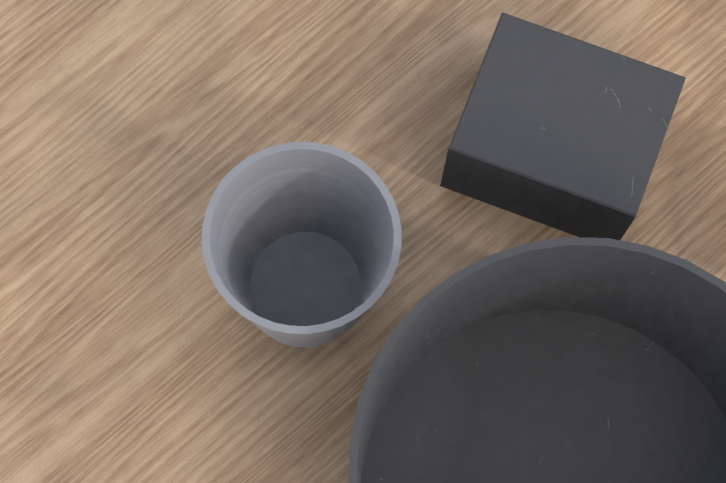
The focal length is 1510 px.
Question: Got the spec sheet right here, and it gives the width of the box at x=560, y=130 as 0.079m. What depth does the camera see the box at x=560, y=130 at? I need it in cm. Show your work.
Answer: Physical size ≈ 7.9 cm (as stated)
Edges: (468, 98), (653, 164)
Size in pixels = sqrt((653 - 468)^2 + (164 - 98)^2) = 196 px
Depth = focal length * physical size / size in pixels = 1510 * 7.9 / 196 = 60.9 cm
